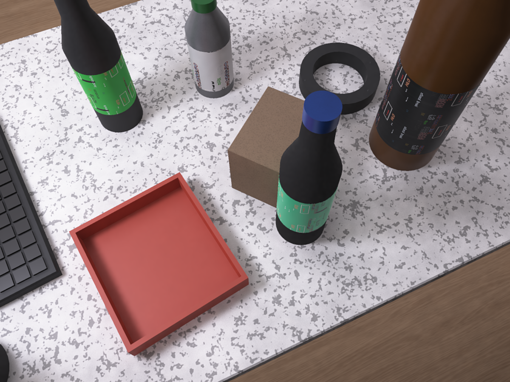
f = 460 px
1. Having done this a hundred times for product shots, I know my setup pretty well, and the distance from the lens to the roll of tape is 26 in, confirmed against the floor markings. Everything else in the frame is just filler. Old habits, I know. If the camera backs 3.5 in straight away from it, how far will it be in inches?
29.5 in.
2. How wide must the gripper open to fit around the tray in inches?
Approximately 5.7 in.
